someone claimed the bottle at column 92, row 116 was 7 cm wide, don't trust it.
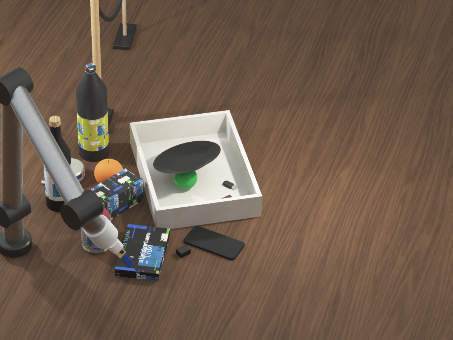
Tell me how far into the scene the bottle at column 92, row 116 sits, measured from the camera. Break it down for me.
Real span ≈ 8.7 cm
Edges: (77, 113), (107, 112)
Span in the image = √((107 - 77)² + (113 - 112)²) = 30 px
Focal length ≈ 1670 px
Distance from the camera = focal length × real span / span in the image = 1670 × 8.7 / 30 = 484.3 cm
